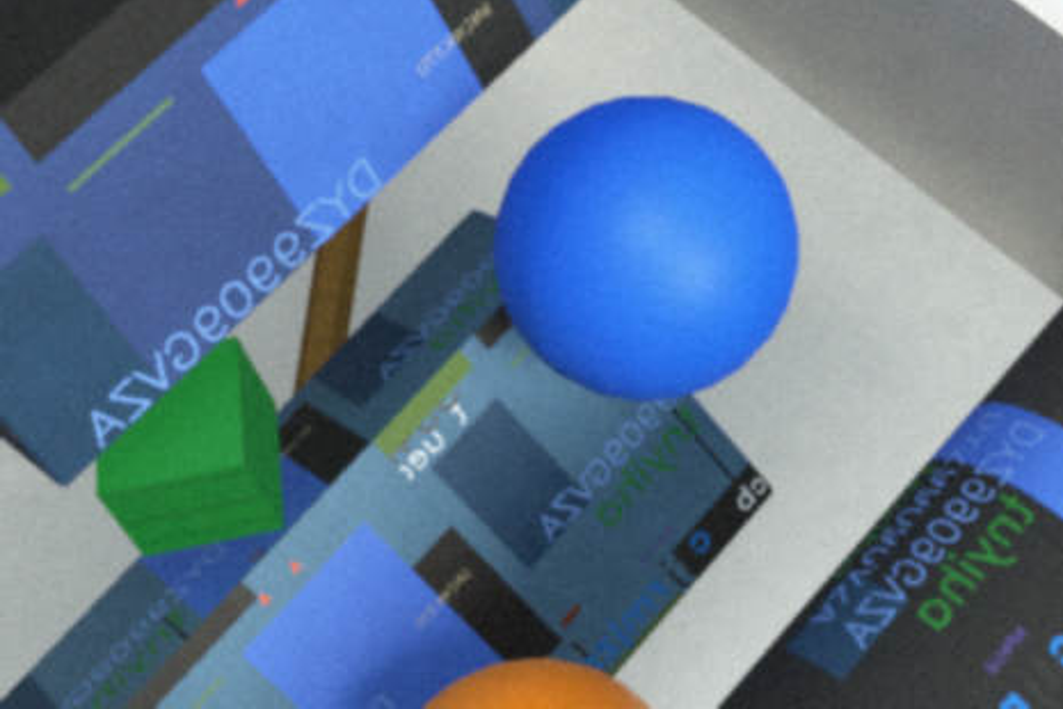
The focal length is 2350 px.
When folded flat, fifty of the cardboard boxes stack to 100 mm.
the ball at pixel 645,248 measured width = 55 mm
